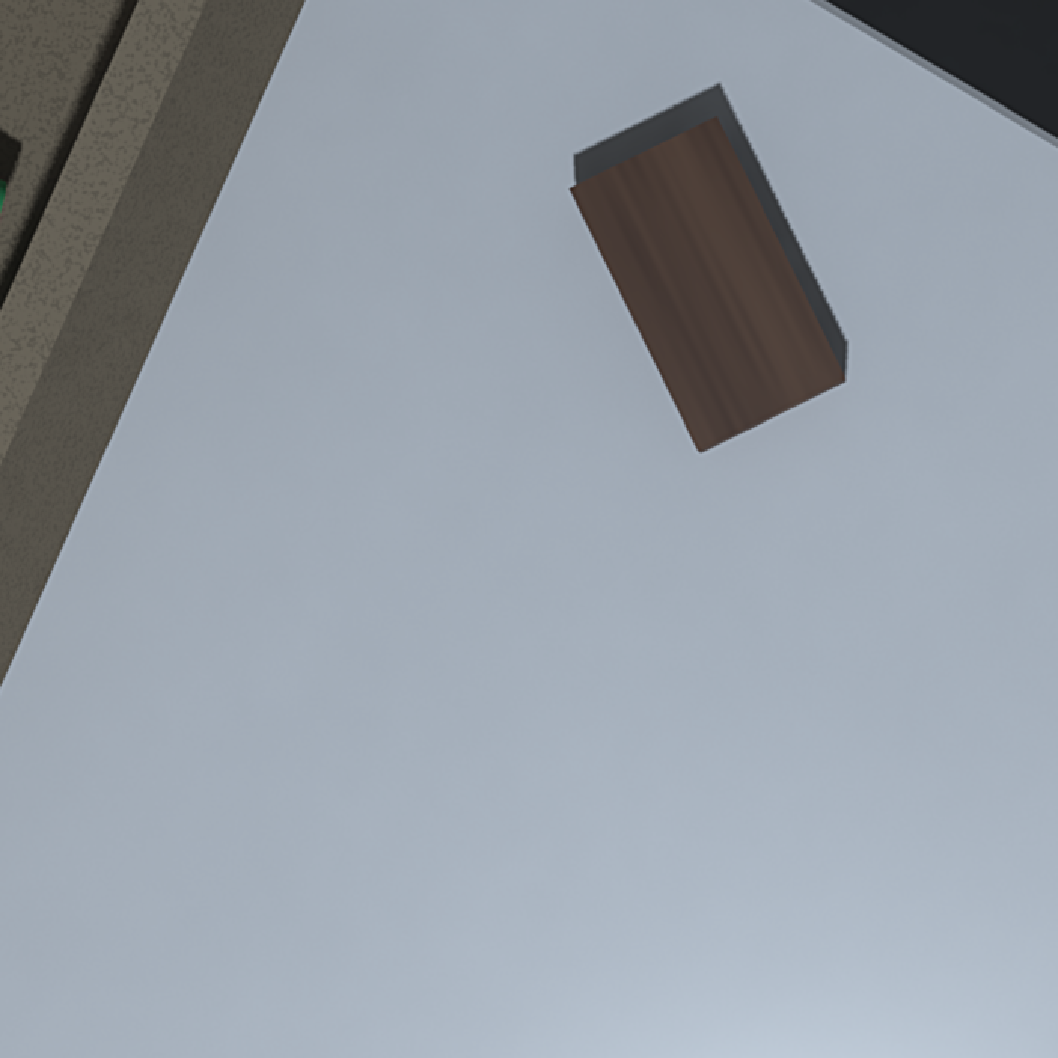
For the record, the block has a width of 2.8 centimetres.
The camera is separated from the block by 53.9 centimetres.
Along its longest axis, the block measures 5.1 centimetres.
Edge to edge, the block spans 2.8 centimetres.
